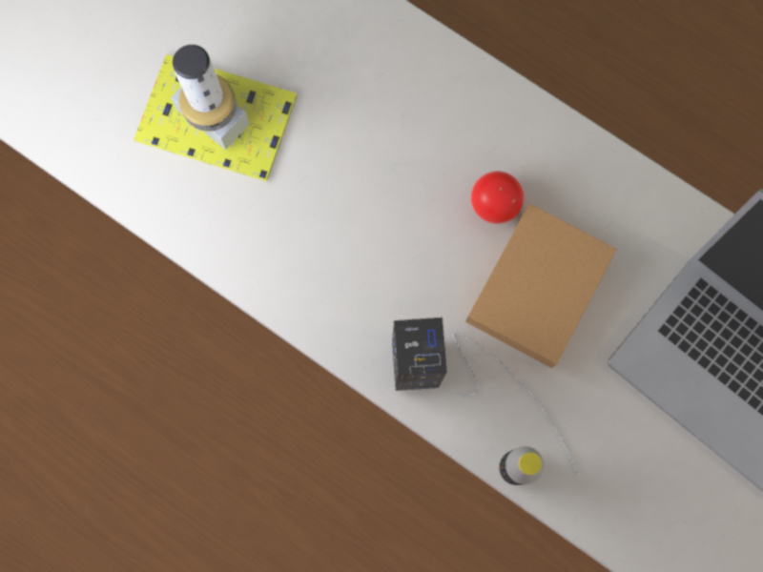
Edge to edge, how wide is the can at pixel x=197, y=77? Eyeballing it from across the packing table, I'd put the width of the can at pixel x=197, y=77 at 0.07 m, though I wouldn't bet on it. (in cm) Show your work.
Distance ≈ 149.9 cm
Edge pixels: (181, 85), (214, 70)
Size in pixels = √((214 - 181)² + (85 - 70)²) = 36 px
Focal length ≈ 1060 px
Actual size = distance · size in pixels / focal length = 149.9 · 36 / 1060 = 5.1 cm
